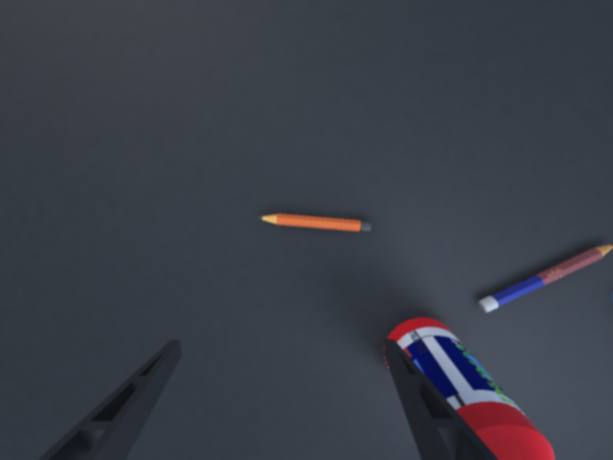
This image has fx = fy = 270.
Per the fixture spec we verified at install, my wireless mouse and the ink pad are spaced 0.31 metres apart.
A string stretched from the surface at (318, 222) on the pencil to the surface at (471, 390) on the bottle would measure 0.149 metres.
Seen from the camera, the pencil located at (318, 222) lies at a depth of 0.219 metres.
